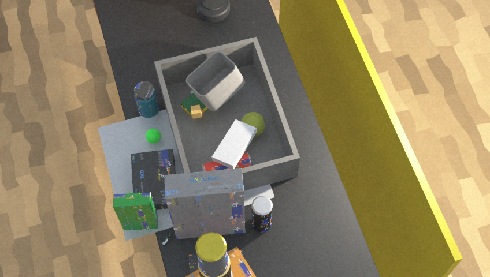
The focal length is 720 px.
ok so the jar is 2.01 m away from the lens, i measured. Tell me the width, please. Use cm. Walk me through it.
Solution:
Distance from the camera ≈ 201.0 cm, as given
Edge pixels: (136, 102), (156, 96)
Size in the image = √((156 - 136)² + (102 - 96)²) = 21 px
Physical size = distance from the camera · size in the image / focal length = 201.0 · 21 / 720 = 5.9 cm
